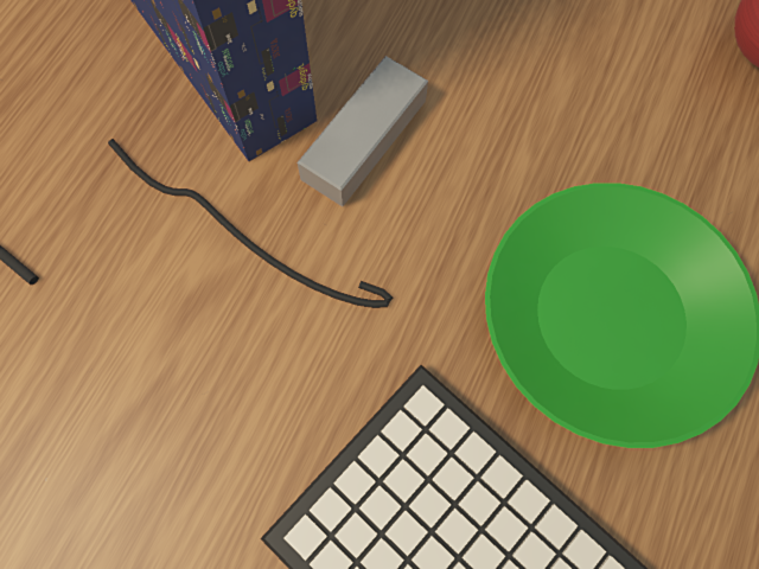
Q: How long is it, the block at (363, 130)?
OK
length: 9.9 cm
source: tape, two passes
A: 9.9 cm
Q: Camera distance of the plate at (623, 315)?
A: About 41 cm
